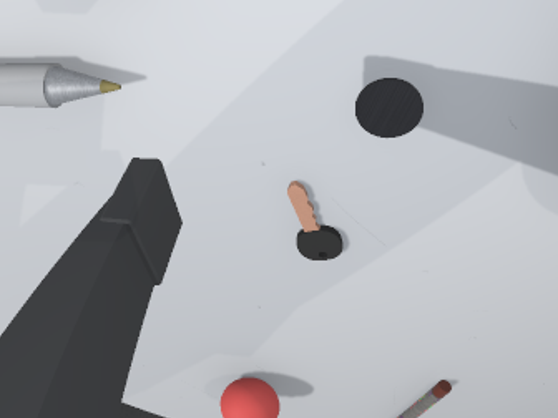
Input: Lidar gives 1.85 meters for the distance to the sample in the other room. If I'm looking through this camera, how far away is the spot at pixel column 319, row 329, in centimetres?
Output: 25.6
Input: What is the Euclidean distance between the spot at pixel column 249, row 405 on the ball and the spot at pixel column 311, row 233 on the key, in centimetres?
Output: 15
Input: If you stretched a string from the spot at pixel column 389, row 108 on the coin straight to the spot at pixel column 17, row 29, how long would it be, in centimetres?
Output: 14
